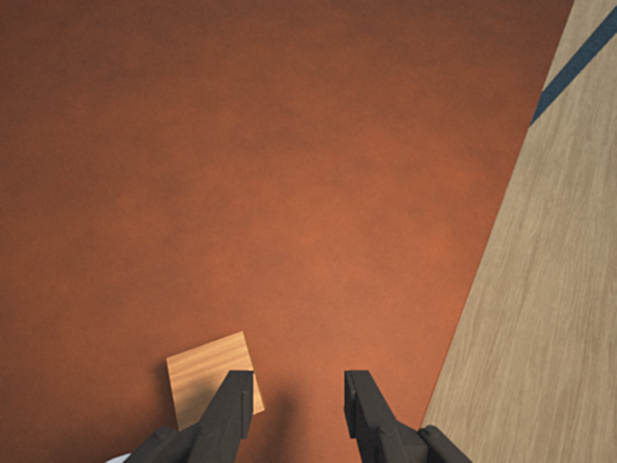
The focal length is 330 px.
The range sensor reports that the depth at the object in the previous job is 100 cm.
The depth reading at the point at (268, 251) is 30.4 cm.
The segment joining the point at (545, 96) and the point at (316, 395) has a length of 164.1 cm.
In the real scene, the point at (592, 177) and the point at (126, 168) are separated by 204.4 cm, point to point.
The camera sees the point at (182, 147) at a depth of 35.1 cm.
